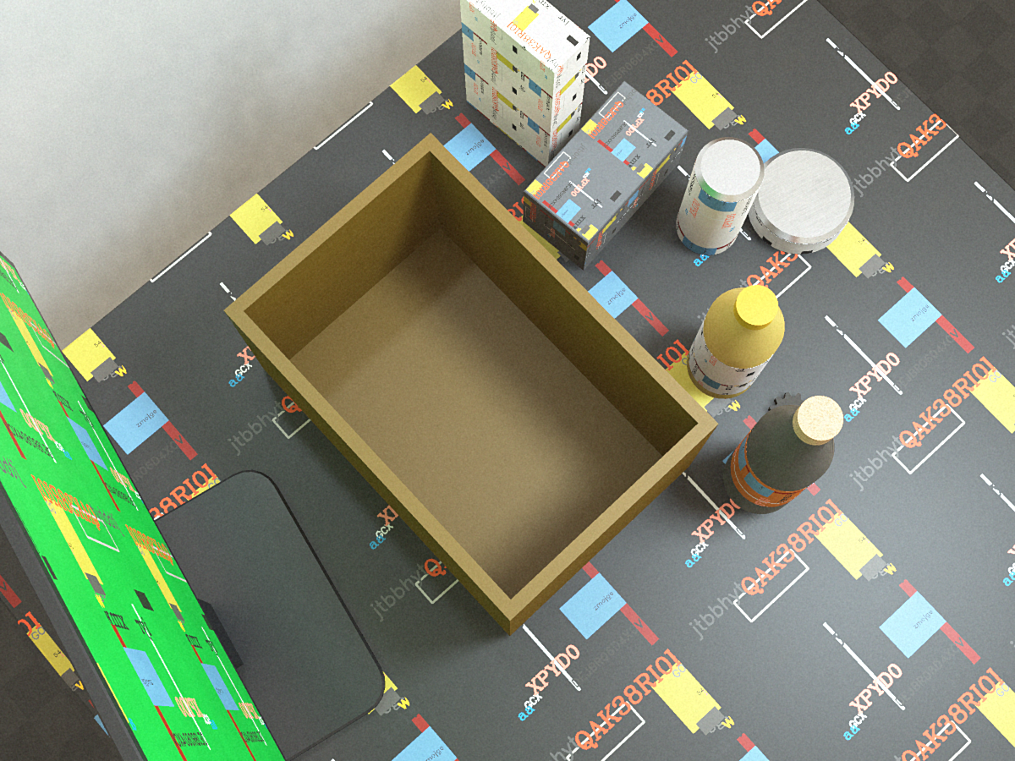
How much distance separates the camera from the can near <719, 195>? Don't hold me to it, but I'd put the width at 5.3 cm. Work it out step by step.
Physical size ≈ 5.1 cm
Endpoints: (688, 186), (750, 206)
Size in pixels = √((750 - 688)² + (206 - 186)²) = 65 px
Focal length ≈ 1420 px
Depth = focal length · physical size / size in pixels = 1420 · 5.1 / 65 = 111.4 cm
